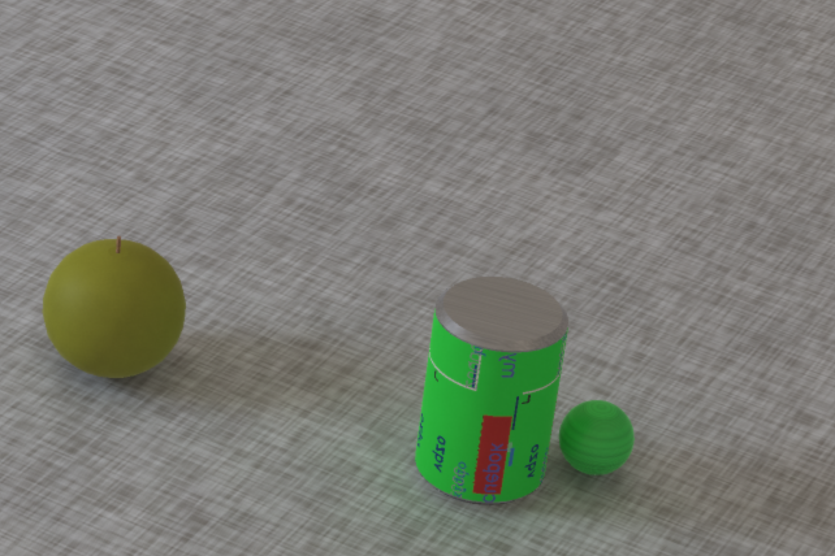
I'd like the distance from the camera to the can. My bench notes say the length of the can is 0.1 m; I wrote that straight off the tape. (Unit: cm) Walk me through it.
Real span ≈ 10.0 cm (your figure)
Edges: (476, 502), (506, 278)
Span in the image = √((506 − 476)² + (502 − 278)²) = 226 px
Focal length ≈ 3090 px
Distance from the camera = focal length × real span ÷ span in the image = 3090 × 10.0 ÷ 226 = 136.7 cm
